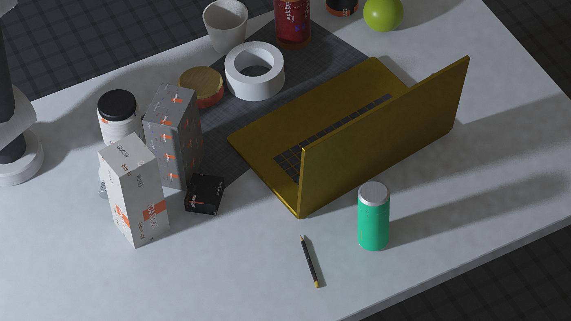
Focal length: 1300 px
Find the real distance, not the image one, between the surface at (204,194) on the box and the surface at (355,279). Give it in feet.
1

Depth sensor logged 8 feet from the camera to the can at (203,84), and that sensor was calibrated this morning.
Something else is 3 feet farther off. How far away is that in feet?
11

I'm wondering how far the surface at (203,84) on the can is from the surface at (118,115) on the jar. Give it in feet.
0.7

